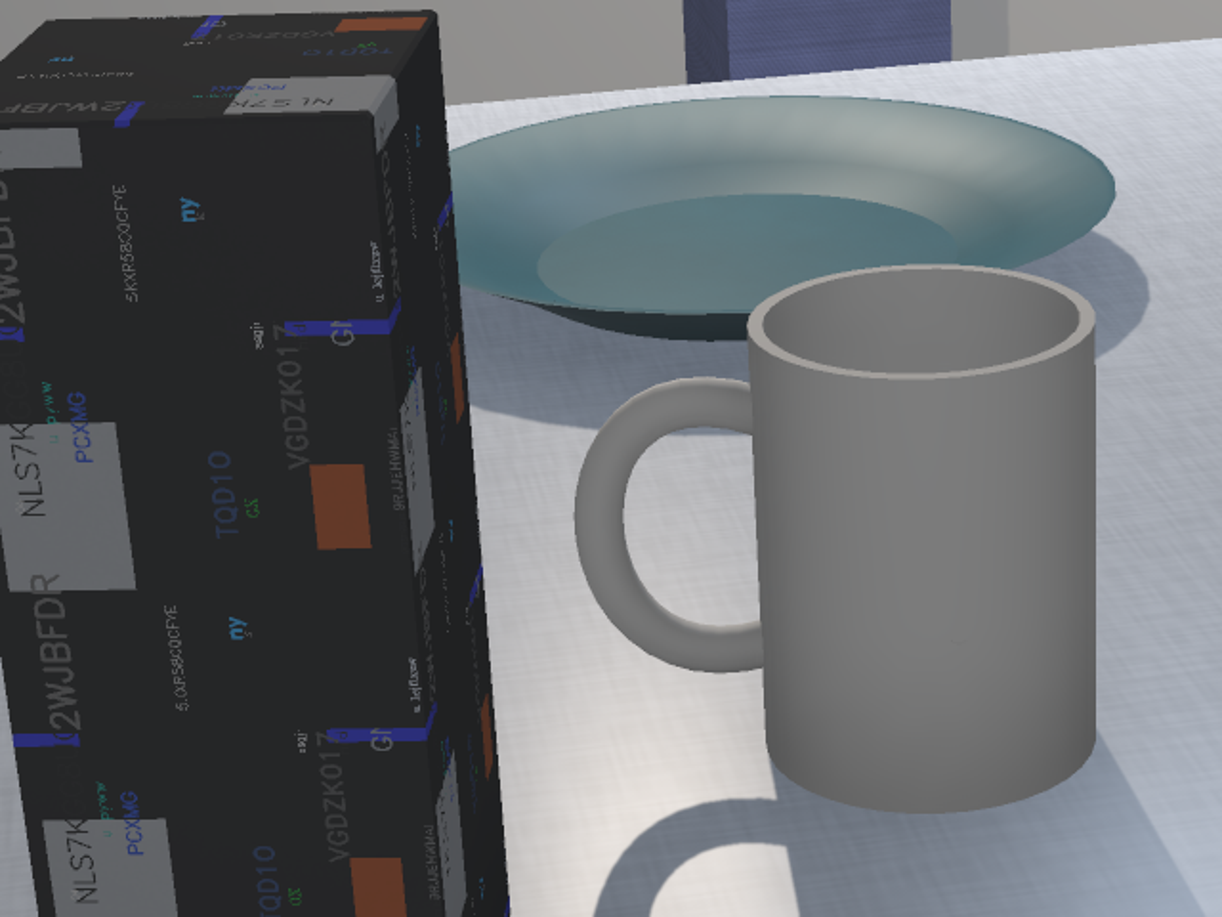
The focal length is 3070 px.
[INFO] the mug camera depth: 588 mm
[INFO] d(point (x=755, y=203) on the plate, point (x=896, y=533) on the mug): 409 mm
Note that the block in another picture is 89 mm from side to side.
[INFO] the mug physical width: 104 mm
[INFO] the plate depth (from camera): 984 mm
